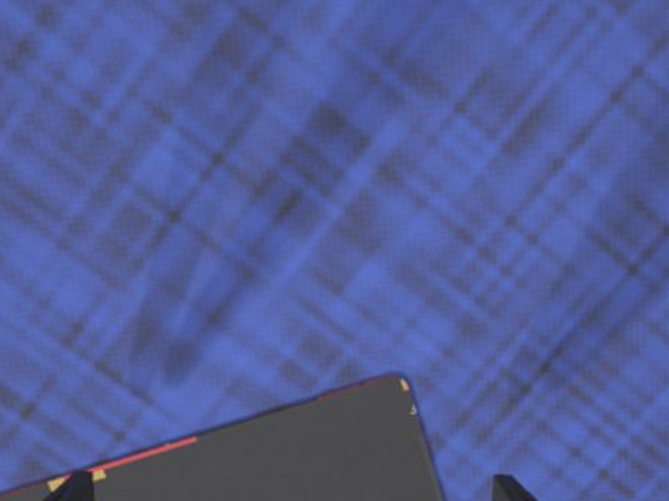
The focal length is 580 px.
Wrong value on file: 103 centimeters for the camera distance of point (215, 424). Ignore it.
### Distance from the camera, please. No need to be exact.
11 centimeters

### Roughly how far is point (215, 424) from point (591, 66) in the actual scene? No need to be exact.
9 centimeters

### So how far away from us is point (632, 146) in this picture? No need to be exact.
10 centimeters

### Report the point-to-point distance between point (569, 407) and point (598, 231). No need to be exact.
3 centimeters

